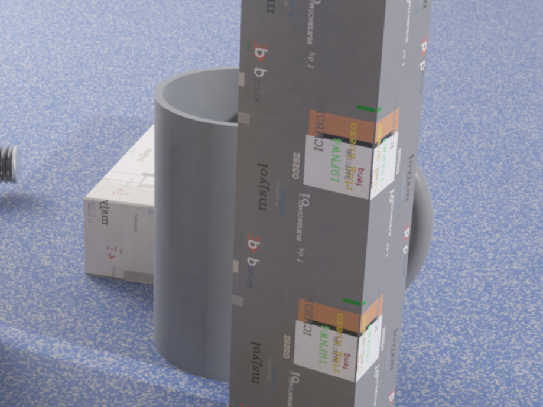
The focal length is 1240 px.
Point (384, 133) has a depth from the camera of 0.35 metres.
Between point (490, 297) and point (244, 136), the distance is 0.21 metres.
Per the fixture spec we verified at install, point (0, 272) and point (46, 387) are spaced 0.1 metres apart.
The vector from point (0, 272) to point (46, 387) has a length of 0.1 metres.
